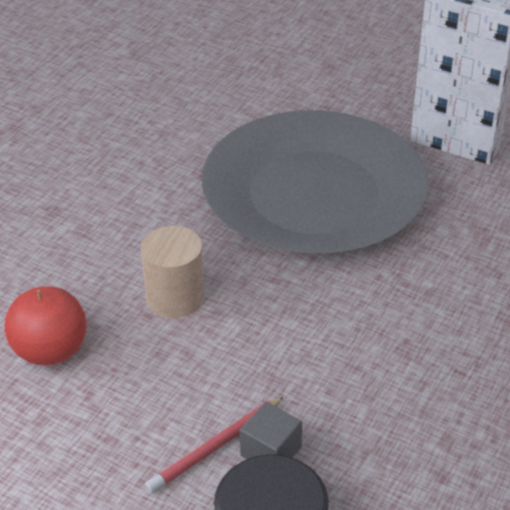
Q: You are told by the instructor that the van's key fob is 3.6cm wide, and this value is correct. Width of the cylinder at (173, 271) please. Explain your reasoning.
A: Distance: about 97.1 cm
Edges: (143, 274), (202, 269)
Apparent span = sqrt((202 - 143)^2 + (274 - 269)^2) = 59 px
Focal length: about 1100 px
Actual span = distance * apparent span / focal length = 97.1 * 59 / 1100 = 5.2 cm
